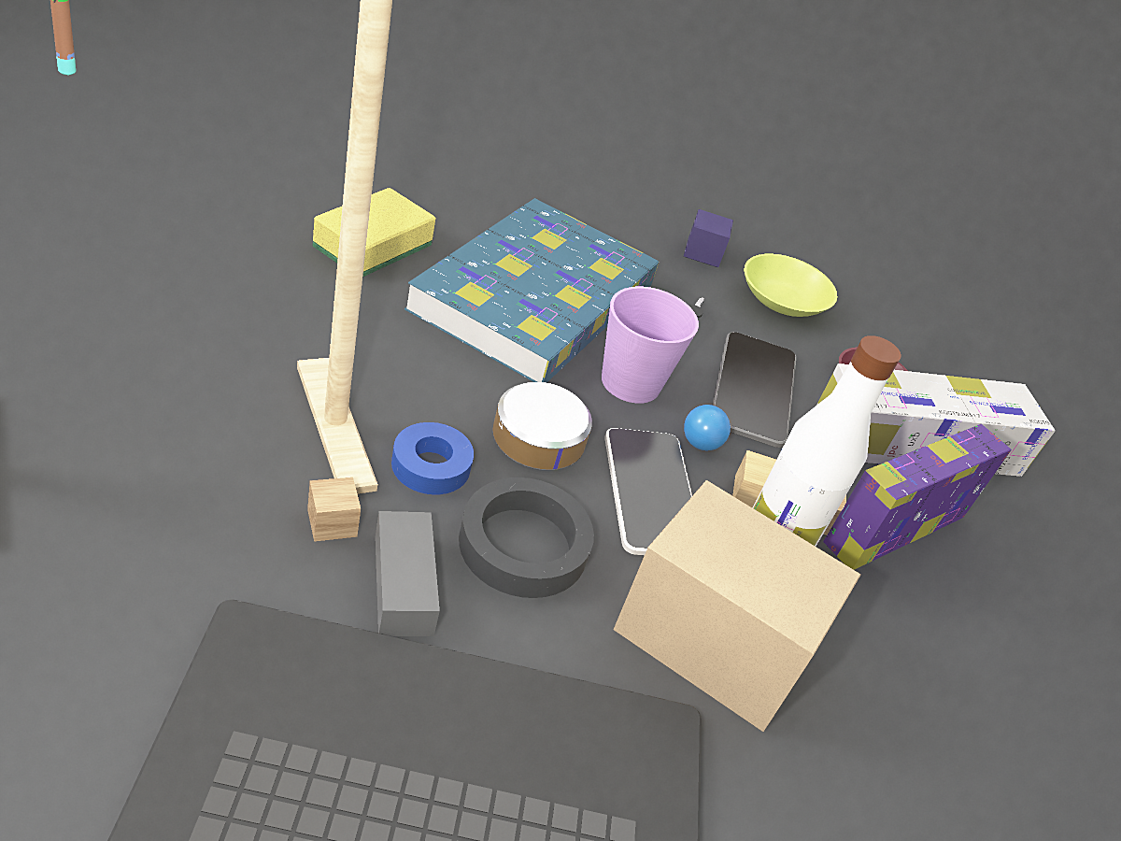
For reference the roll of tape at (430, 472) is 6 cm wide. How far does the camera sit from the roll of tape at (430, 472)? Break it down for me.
True size = 6.0 cm (given)
Endpoints: (393, 450), (470, 466)
Size in the image = sqrt((470 - 393)^2 + (466 - 450)^2) = 79 px
Focal length ≈ 1020 px
Depth = focal length * true size / size in the image = 1020 * 6.0 / 79 = 77.5 cm
